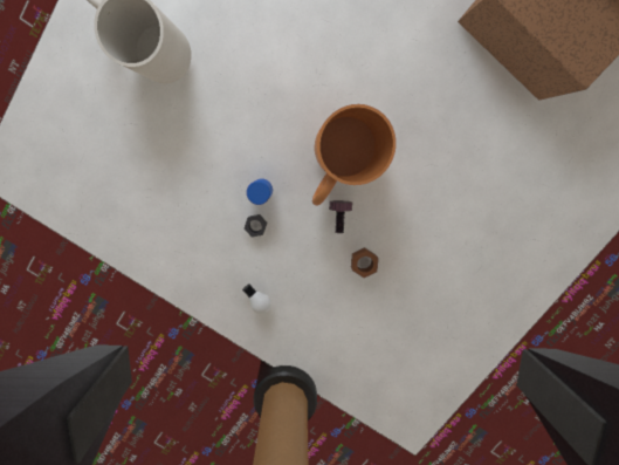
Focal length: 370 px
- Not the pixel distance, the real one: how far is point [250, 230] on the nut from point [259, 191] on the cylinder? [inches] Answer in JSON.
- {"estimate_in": 2.5}
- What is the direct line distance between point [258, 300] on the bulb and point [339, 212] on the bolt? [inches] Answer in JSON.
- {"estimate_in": 6.1}
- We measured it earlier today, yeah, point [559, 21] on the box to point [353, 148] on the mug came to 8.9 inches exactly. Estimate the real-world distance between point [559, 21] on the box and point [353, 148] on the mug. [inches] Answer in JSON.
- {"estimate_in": 8.9}
